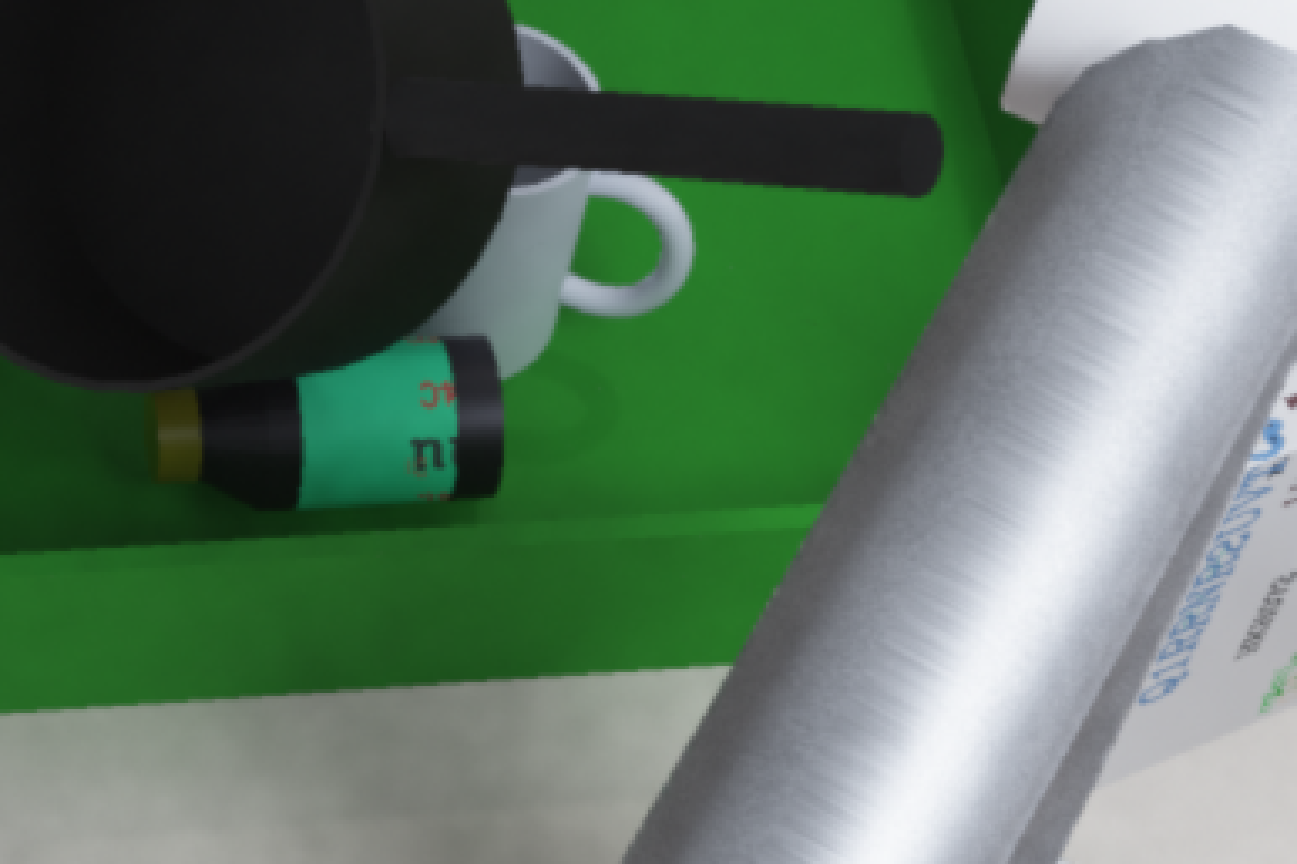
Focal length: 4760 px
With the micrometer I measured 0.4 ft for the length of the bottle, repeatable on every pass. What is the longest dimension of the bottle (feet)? 0.4 ft
